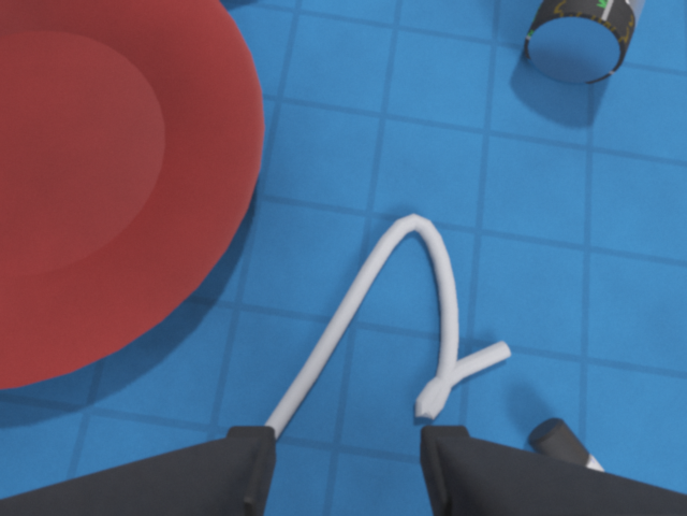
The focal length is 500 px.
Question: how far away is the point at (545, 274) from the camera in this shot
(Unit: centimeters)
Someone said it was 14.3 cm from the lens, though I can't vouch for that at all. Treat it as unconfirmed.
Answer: 16.9

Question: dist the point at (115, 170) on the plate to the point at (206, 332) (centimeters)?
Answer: 6.2

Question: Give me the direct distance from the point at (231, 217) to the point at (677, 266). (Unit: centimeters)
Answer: 15.1

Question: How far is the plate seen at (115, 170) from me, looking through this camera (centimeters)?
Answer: 16.6

